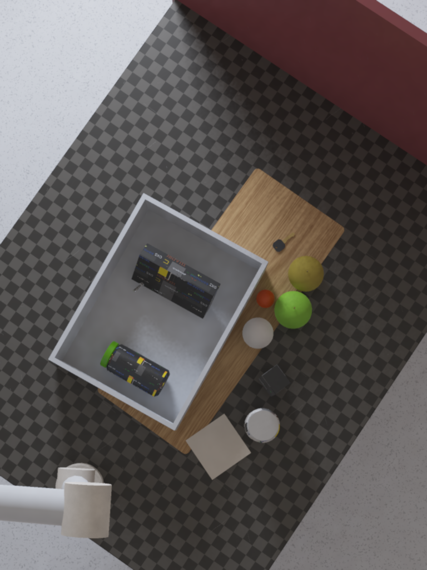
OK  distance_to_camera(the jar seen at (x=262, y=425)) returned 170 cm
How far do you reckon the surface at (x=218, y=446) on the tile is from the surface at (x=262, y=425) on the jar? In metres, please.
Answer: It comes to 0.11 m.
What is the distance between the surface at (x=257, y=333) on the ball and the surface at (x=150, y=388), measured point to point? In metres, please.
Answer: I get 0.18 m.
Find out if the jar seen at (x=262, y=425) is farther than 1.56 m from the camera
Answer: Yep
